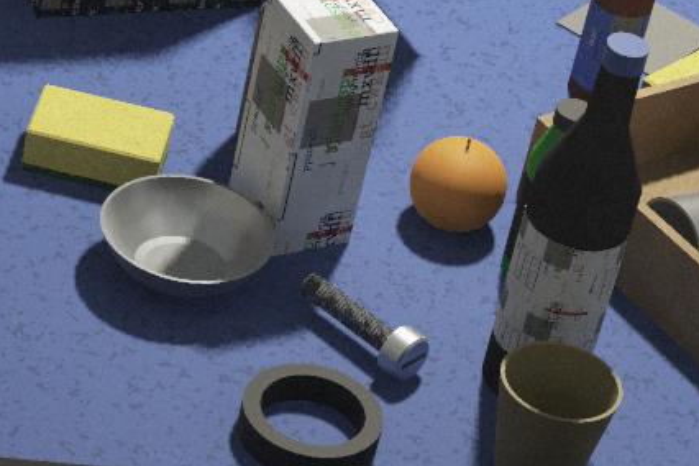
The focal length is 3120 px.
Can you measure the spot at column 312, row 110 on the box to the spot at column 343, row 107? approximately 0.03 m
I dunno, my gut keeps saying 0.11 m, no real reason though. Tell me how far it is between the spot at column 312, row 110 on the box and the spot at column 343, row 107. approximately 0.03 m
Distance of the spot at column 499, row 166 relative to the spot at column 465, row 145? approximately 0.03 m
